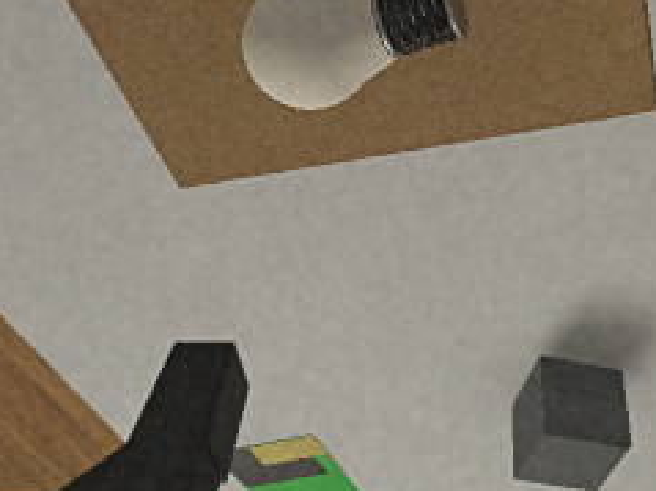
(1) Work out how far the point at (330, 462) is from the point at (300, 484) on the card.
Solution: Looks like 2.8 centimetres.
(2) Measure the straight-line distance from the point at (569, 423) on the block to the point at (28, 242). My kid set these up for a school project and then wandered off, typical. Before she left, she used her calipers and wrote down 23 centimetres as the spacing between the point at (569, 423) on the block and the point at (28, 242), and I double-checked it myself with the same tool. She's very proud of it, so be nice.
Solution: 23 centimetres, going by the figure you gave.
